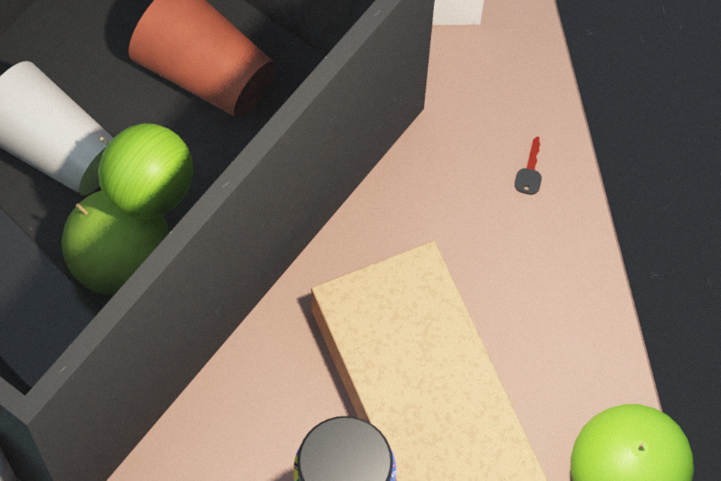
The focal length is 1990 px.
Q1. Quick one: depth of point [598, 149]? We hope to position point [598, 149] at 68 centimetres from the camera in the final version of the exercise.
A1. About 228 centimetres from the camera.

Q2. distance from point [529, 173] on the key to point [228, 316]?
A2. Looks like 25 centimetres.

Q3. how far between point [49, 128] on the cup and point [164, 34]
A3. Just about 11 centimetres.

